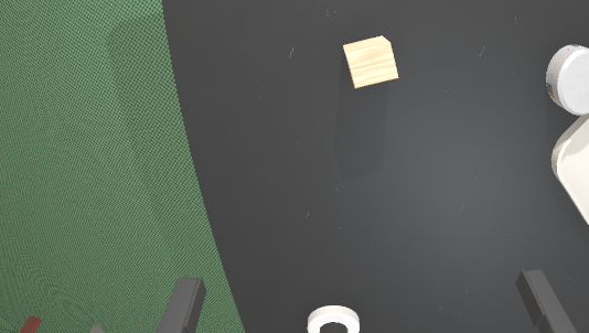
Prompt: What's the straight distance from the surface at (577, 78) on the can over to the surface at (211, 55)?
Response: 42.3 cm.

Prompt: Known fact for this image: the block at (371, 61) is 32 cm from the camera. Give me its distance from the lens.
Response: 32 cm.

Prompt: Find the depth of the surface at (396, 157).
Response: 42.3 cm.

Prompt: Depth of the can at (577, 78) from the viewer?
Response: 31.5 cm.

